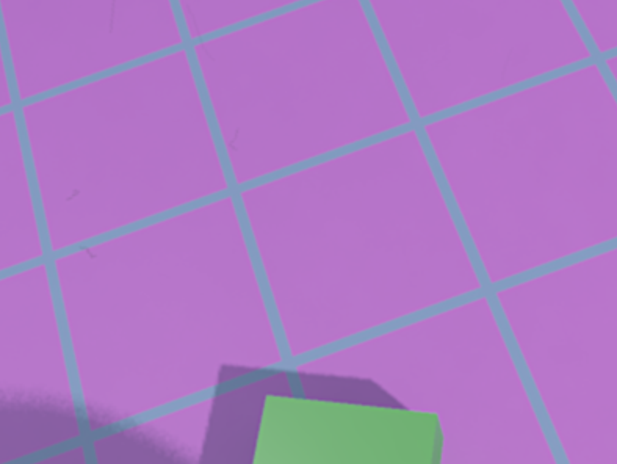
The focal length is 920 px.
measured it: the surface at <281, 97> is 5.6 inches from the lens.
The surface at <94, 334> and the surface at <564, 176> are 2.7 inches apart.
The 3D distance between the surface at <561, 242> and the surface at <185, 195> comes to 2.2 inches.
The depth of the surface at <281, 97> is 5.6 inches.
